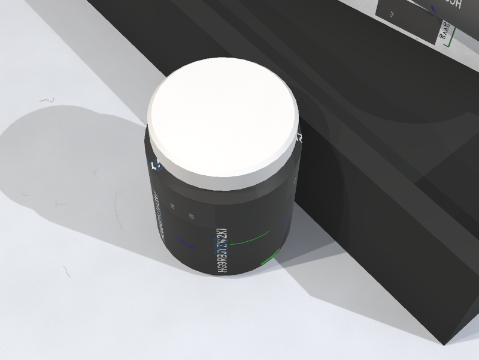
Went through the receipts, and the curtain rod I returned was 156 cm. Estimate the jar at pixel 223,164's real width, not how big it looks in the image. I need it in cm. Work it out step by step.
Depth ≈ 34.5 cm
Edges: (146, 157), (297, 175)
Span in the image = √((297 − 146)² + (175 − 157)²) = 152 px
Focal length ≈ 730 px
Actual span = depth × span in the image ÷ focal length = 34.5 × 152 ÷ 730 = 7.2 cm
